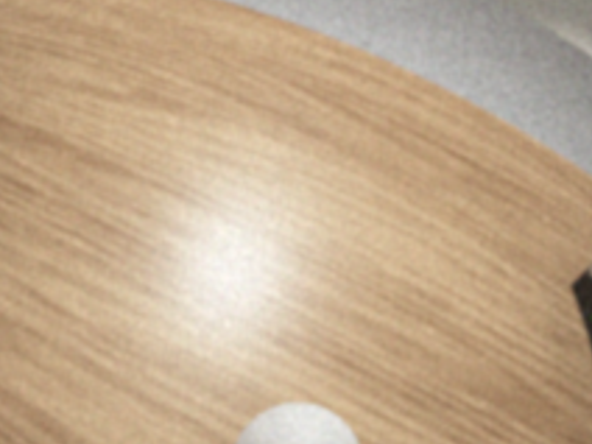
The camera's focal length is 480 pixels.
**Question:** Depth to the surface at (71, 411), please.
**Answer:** Around 0.199 metres.

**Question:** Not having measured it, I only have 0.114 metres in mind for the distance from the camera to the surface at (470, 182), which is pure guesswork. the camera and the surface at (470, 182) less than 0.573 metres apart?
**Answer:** Yes.

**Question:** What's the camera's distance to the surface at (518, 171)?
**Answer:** Around 0.429 metres.

